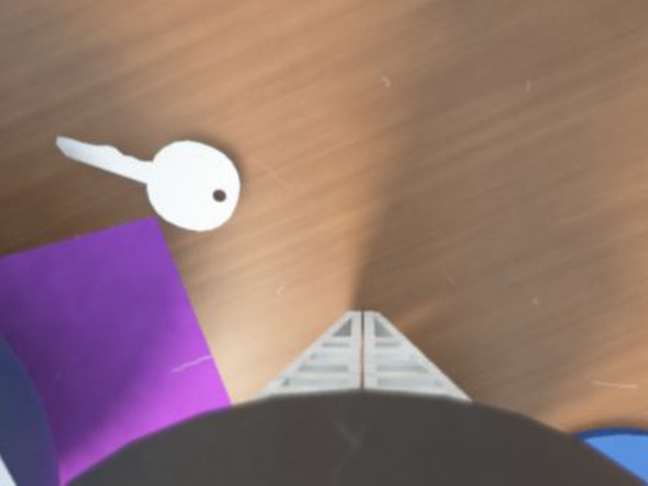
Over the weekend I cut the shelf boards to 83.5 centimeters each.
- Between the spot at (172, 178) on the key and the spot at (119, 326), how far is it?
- 4.8 centimeters
